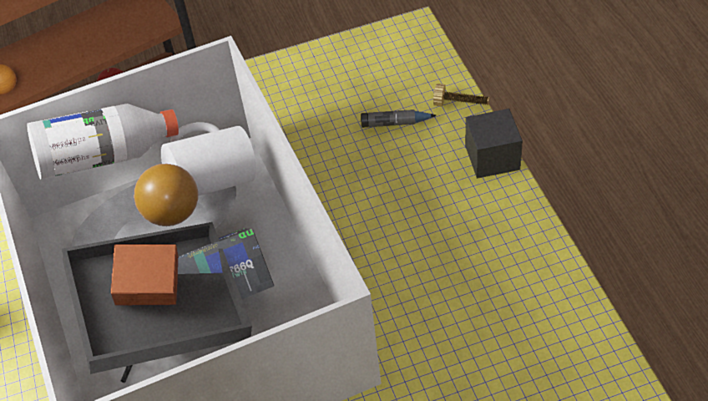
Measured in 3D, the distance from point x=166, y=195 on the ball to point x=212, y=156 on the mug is 3.7 in.
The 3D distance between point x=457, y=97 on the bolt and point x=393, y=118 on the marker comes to 3.4 in.
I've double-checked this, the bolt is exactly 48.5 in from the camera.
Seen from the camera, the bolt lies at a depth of 48.5 in.
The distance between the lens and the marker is 48 in.
